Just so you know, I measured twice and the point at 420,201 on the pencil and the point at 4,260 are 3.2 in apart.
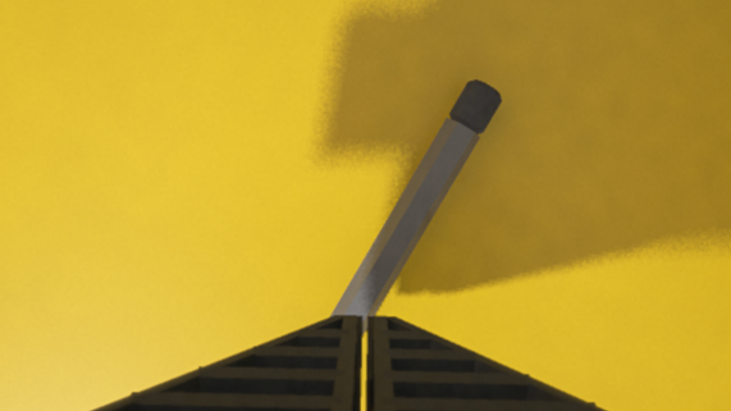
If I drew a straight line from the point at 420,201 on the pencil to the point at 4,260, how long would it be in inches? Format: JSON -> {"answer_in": 3.2}
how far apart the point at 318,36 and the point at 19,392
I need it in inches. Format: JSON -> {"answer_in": 3.6}
